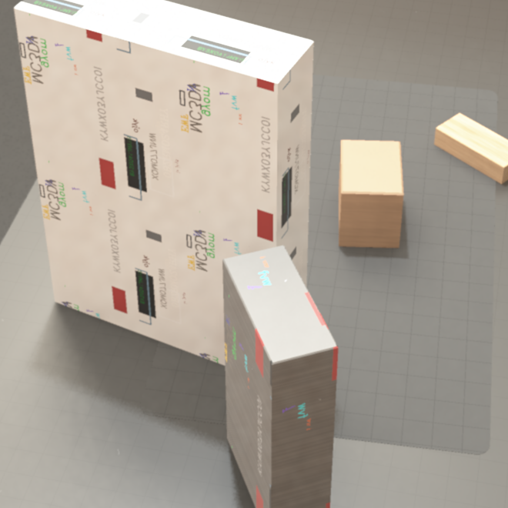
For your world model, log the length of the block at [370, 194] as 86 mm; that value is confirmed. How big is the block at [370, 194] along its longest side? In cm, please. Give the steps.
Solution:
True span ≈ 8.6 cm (as stated)
Answer: 8.6 cm
